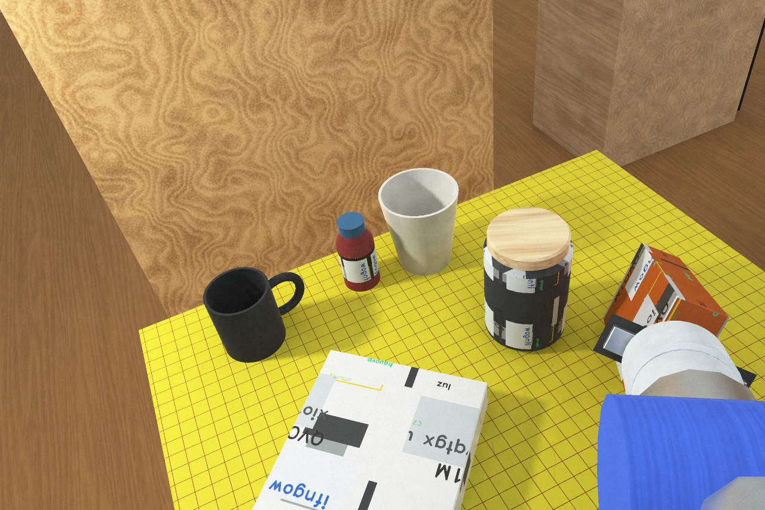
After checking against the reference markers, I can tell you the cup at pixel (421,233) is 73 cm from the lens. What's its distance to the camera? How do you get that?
Distance = 73.0 cm (from the question)
So the depth is 73.0 cm.
